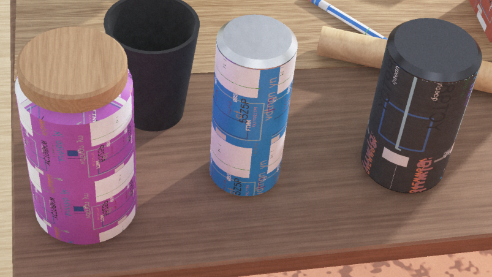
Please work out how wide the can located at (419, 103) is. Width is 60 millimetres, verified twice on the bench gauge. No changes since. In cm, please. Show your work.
Real span: about 6.0 cm (your figure)
Answer: 6.0 cm
